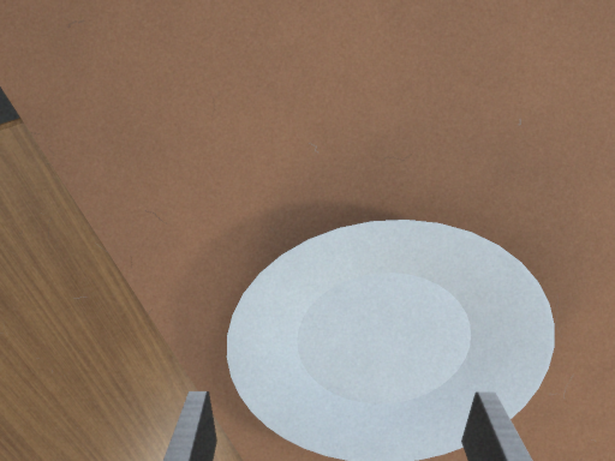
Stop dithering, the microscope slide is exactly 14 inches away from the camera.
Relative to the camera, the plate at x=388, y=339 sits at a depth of 9.5 inches.
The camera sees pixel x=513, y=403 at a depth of 9.6 inches.
